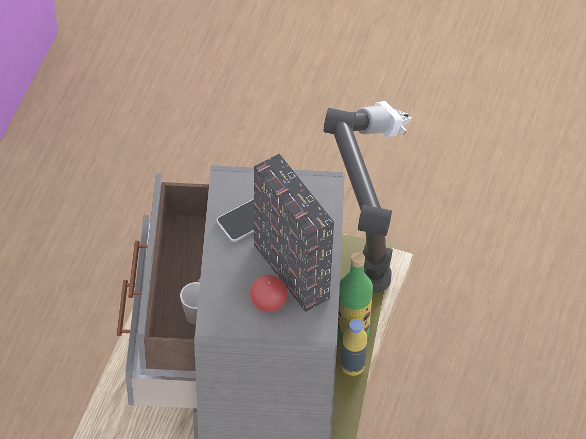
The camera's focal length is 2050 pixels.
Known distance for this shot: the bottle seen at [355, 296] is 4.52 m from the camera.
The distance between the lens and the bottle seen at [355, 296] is 4.52 m.
